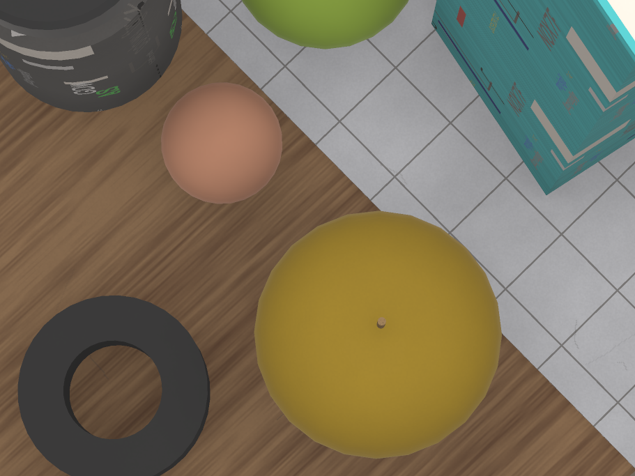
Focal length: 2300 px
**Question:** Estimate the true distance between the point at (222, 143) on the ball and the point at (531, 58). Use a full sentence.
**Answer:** The 3D distance between the point at (222, 143) on the ball and the point at (531, 58) comes to 11.9 centimetres.

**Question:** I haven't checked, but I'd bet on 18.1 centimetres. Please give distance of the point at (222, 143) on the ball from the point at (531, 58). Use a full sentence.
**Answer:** A straight line from the point at (222, 143) on the ball to the point at (531, 58) would be 11.9 centimetres long.

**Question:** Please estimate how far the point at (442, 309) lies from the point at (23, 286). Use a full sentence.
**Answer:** The point at (442, 309) and the point at (23, 286) are 15.3 centimetres apart.

